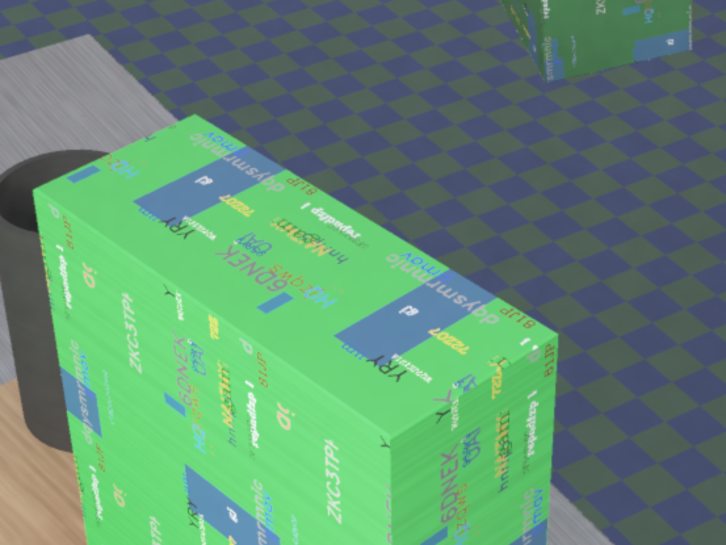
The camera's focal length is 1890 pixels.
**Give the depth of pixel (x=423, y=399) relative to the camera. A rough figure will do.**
The distance from the camera to pixel (x=423, y=399) is 51 cm.

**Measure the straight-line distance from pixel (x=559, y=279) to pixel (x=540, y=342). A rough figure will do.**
The straight-line distance between pixel (x=559, y=279) and pixel (x=540, y=342) is 189 cm.

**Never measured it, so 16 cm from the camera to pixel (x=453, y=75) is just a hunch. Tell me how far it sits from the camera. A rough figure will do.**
The distance between the lens and pixel (x=453, y=75) is 282 cm.

